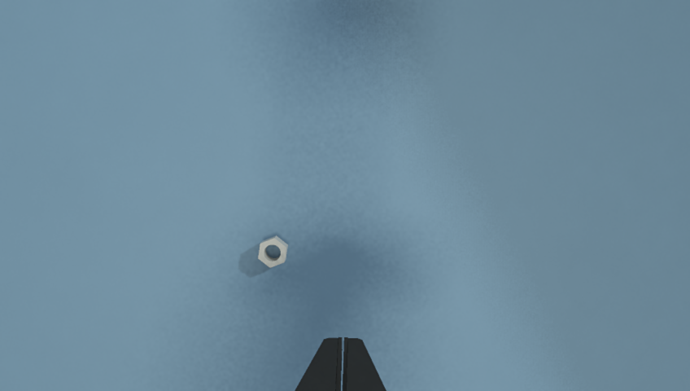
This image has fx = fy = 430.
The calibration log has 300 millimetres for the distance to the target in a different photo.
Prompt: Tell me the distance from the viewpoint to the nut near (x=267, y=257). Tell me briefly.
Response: In camera coordinates, the nut near (x=267, y=257) has a depth of 210 millimetres.

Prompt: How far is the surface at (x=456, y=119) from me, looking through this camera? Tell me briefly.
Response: The surface at (x=456, y=119) is at a depth of 211 millimetres.

